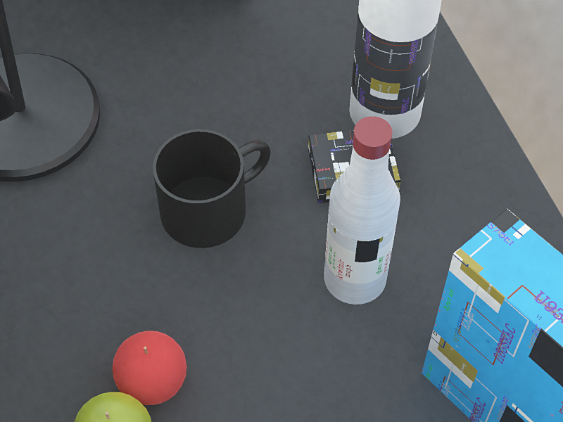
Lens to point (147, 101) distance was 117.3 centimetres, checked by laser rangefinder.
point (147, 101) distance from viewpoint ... 117.3 centimetres
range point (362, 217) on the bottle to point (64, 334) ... 30.8 centimetres
